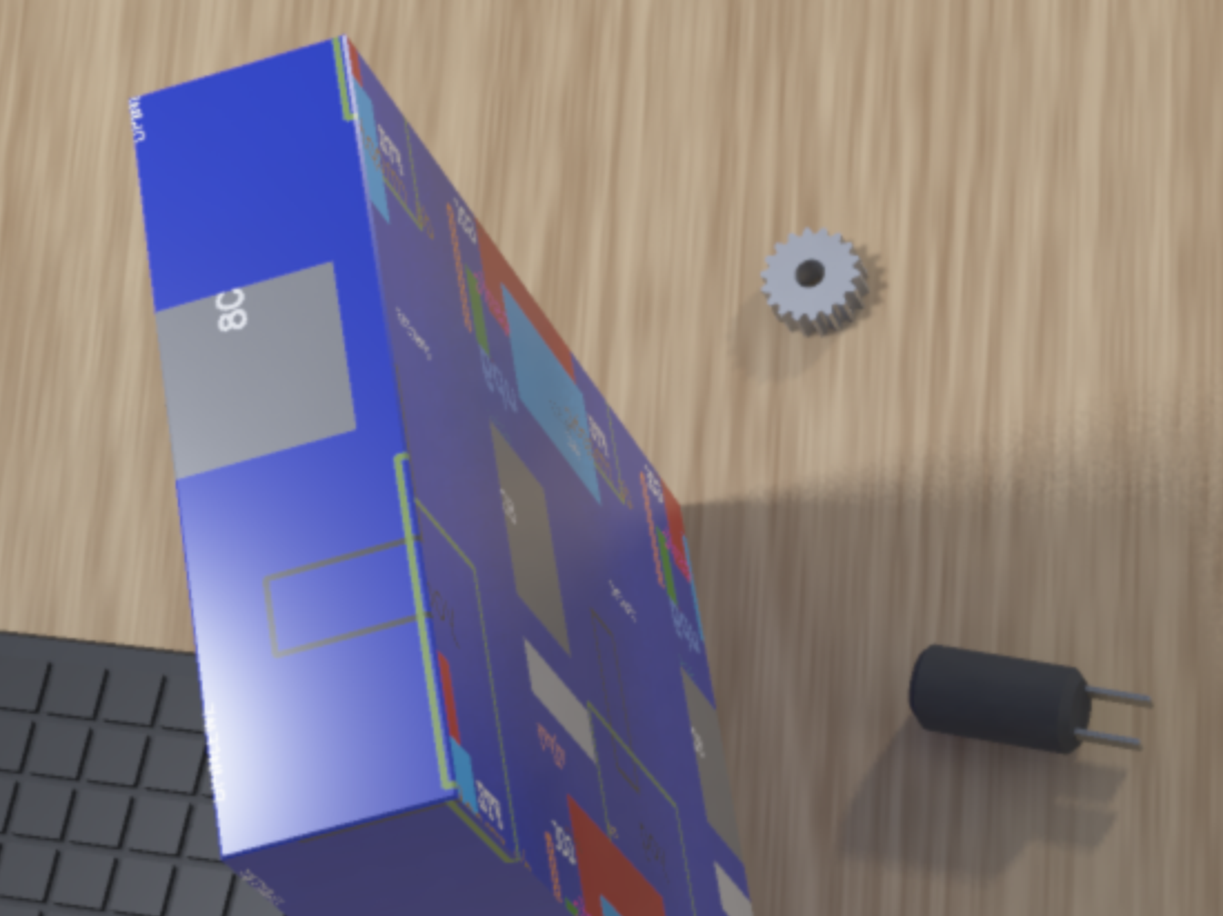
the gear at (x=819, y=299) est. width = 0.029 meters
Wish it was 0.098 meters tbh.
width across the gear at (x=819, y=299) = 0.029 meters
